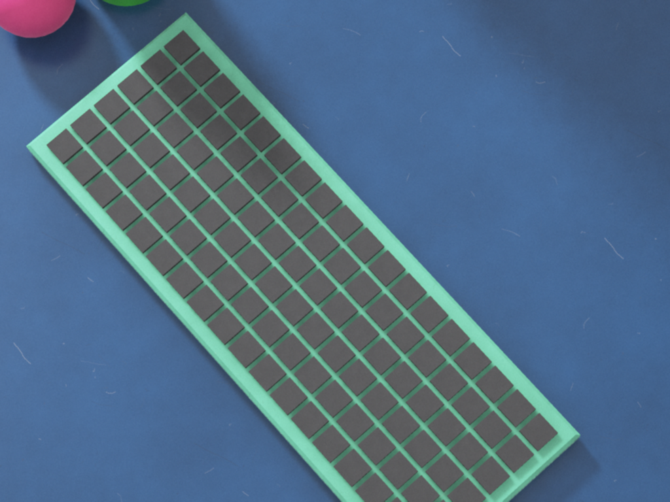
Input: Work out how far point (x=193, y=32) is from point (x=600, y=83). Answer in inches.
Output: 10in
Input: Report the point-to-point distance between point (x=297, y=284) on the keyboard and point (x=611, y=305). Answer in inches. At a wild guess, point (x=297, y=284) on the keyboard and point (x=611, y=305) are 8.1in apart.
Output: 7.5in
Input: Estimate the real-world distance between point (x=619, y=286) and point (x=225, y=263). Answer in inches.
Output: 9.4in
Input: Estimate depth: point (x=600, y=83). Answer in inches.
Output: 47.5in
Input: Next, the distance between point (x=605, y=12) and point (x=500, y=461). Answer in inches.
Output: 11.5in
